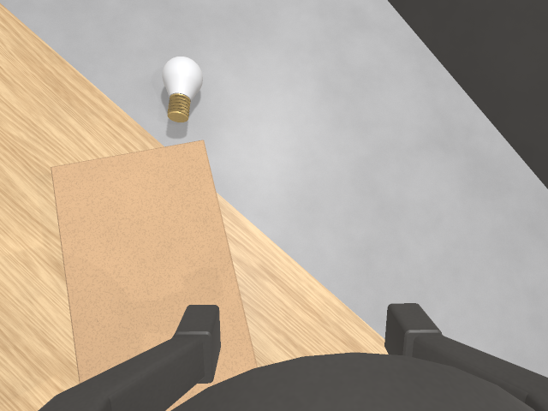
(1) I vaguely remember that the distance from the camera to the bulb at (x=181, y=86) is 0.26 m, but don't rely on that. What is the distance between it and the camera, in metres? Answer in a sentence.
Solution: It's roughly 0.276 m from the lens.
